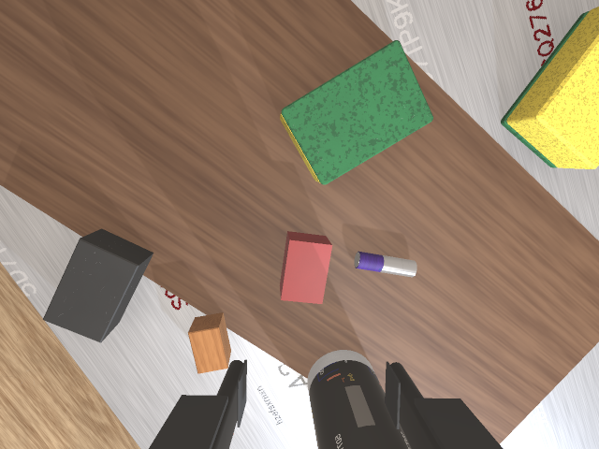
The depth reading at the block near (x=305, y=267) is 9.4 inches.
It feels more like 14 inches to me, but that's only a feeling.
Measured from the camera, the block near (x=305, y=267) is 9.4 inches away.
